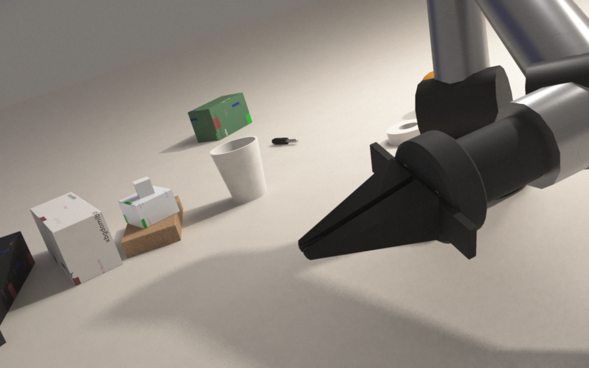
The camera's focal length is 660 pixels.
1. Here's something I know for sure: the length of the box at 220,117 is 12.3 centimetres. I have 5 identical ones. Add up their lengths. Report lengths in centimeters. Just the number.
61.5
